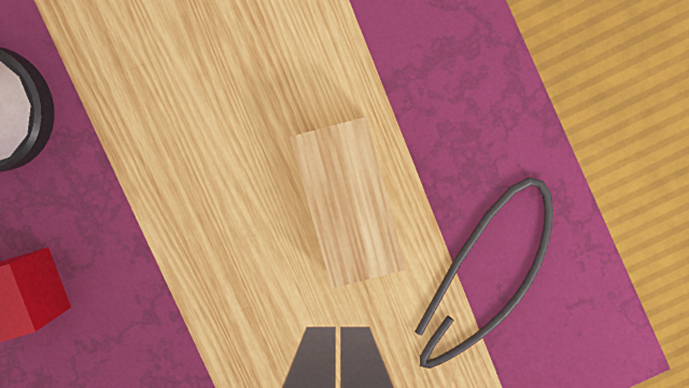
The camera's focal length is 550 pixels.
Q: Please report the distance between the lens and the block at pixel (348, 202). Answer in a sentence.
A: It's roughly 375 mm from the lens.
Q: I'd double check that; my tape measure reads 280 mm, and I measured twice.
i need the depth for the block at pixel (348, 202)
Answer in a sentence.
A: The depth is 280 mm.
